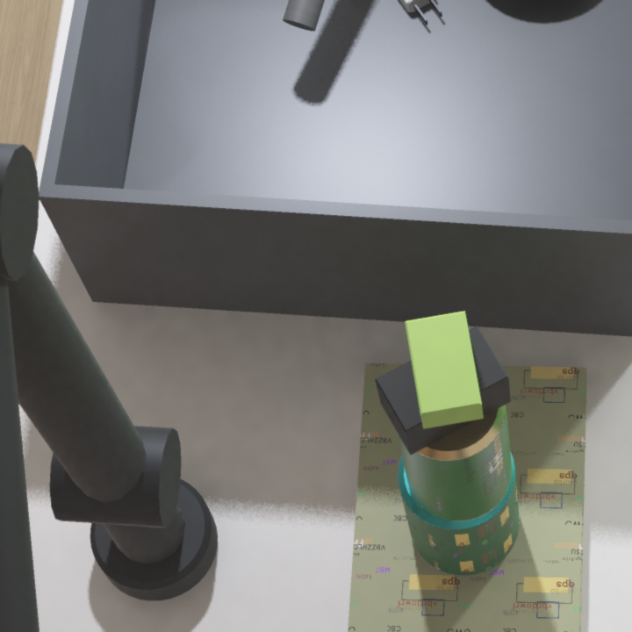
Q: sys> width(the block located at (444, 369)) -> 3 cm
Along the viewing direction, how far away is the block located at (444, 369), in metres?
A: 1.09 m
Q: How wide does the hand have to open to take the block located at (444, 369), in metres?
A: 0.03 m
